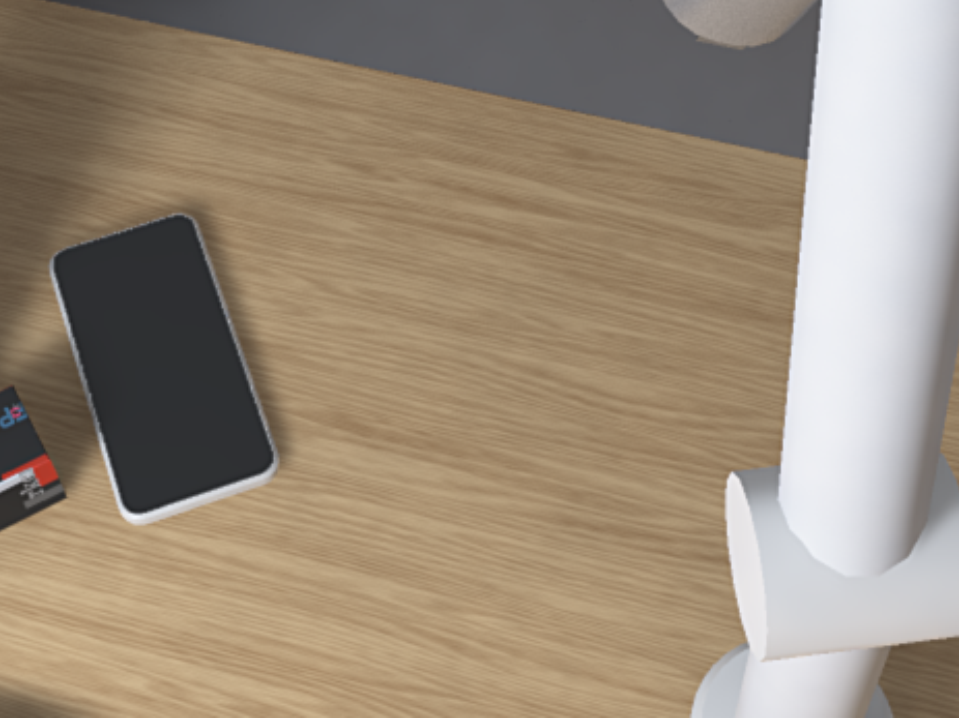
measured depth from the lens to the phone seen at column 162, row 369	91 cm
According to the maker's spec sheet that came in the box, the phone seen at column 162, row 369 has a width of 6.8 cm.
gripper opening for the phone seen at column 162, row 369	6.8 cm
